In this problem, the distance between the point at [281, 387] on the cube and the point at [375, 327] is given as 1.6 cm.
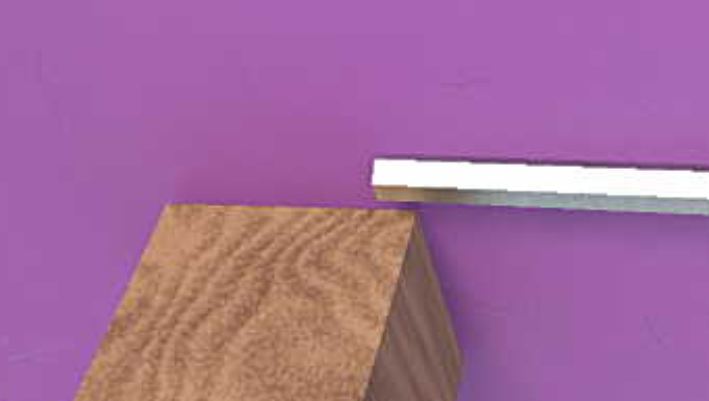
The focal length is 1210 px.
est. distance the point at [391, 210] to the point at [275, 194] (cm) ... 2
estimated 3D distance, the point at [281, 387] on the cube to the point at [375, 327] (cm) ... 1.6
